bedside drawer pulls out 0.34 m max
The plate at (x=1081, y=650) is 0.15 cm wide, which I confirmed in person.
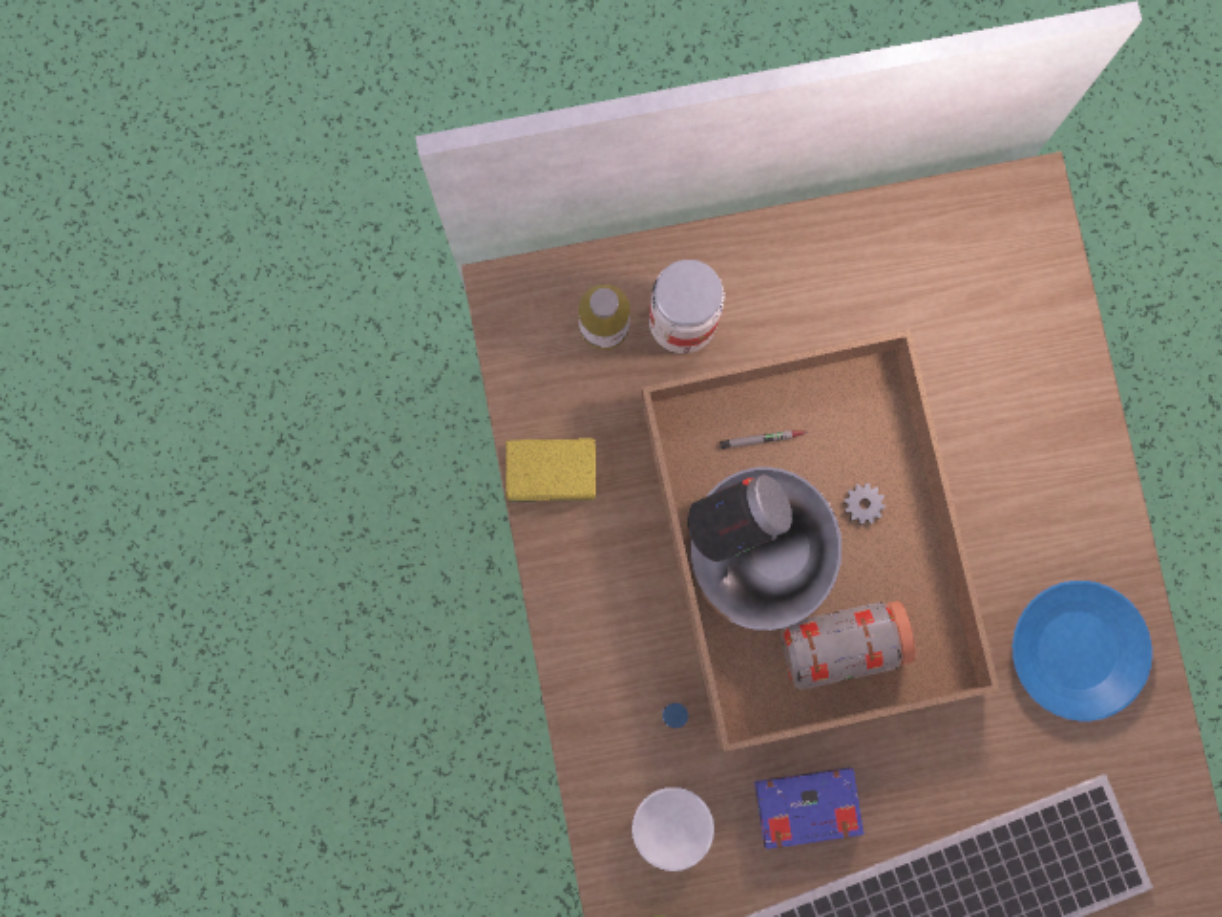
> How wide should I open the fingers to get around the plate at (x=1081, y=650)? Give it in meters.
About 0.15 m, going by the photo. Is 0.15 cm a typo?
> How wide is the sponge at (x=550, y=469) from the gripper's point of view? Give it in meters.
Just about 0.07 m.
